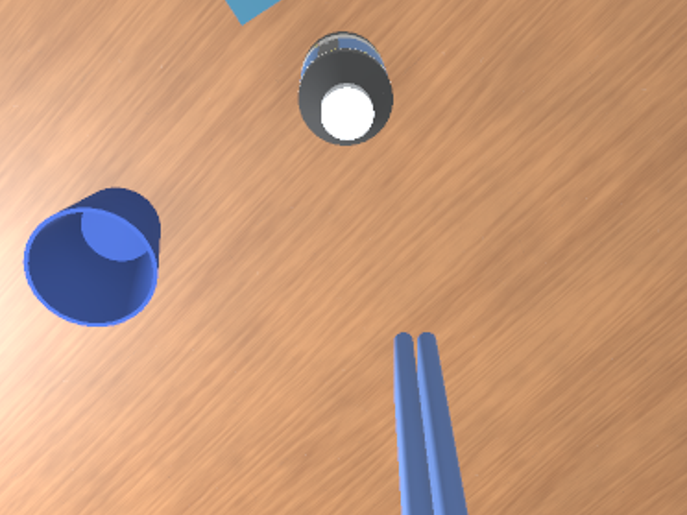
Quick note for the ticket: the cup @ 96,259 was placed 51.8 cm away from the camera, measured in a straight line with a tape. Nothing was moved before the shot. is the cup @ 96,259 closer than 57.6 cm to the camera Yep.
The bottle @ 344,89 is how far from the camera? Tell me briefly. It's 38.1 cm away.
